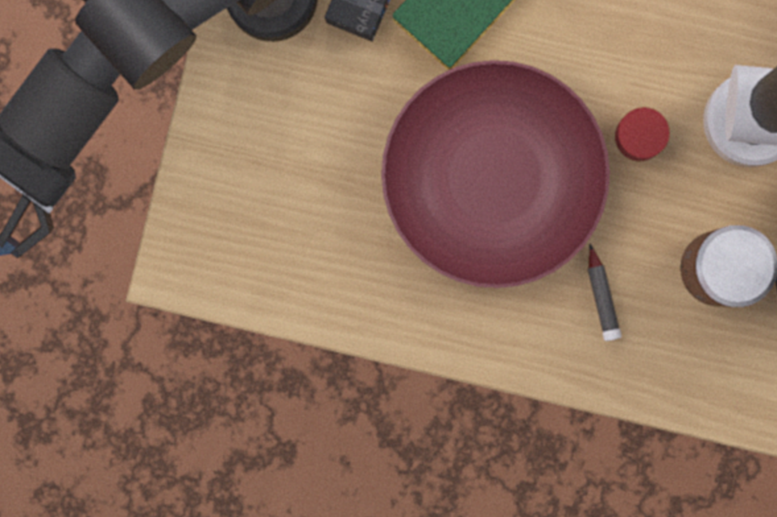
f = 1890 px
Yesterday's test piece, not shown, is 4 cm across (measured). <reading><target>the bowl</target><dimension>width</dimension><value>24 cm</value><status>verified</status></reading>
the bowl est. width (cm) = 24
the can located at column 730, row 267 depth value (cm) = 189
